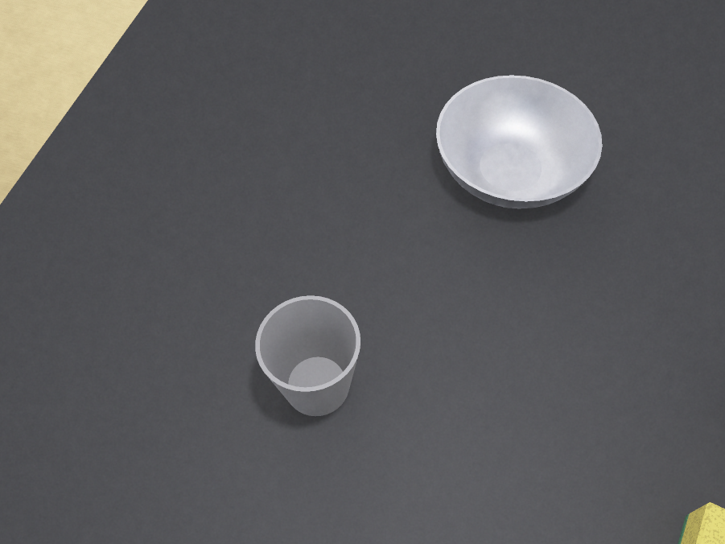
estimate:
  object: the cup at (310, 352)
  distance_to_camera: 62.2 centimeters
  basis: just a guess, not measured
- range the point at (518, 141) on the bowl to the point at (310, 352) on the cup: 28.7 centimeters
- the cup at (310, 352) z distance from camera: 55.2 centimeters
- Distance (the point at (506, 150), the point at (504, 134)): 1.9 centimeters
